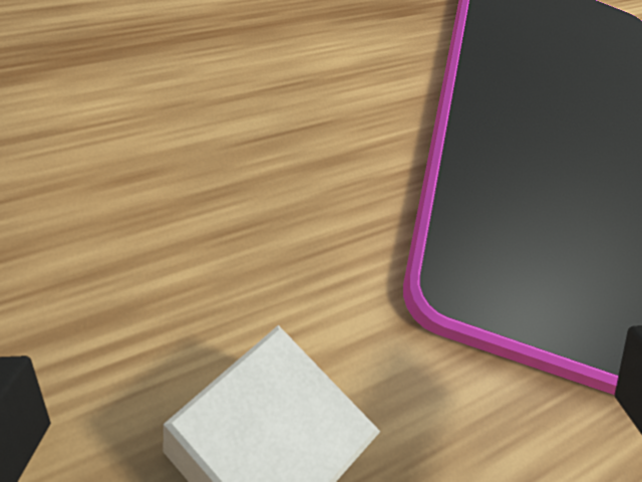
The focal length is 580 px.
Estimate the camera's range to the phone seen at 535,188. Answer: Around 17 cm.
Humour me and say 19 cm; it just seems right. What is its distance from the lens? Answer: Around 17 cm.
